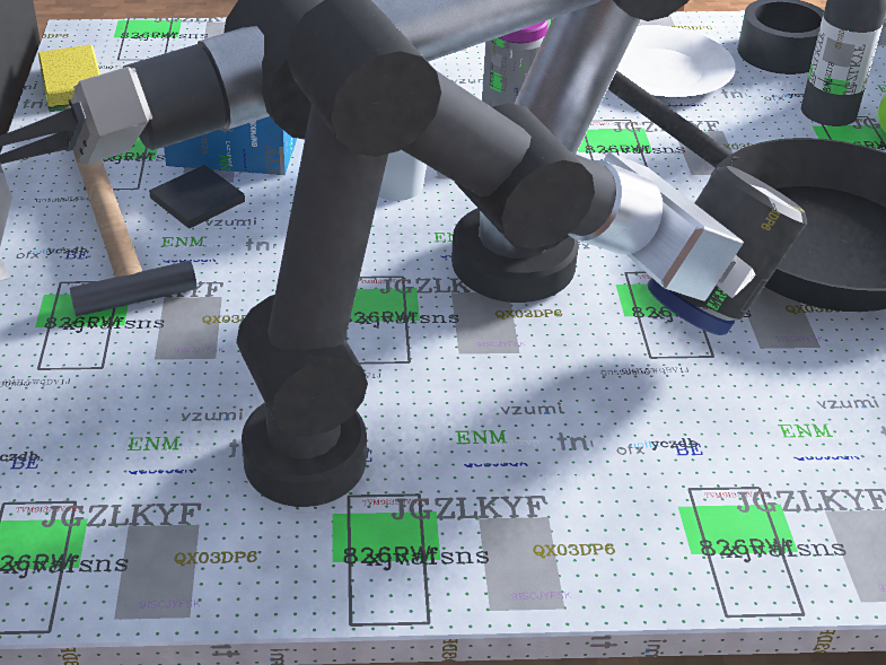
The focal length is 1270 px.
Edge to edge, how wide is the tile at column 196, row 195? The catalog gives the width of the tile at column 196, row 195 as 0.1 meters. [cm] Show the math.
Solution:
Physical size = 10.0 cm, as given
There's nothing to calculate: the width is 10.0 cm.
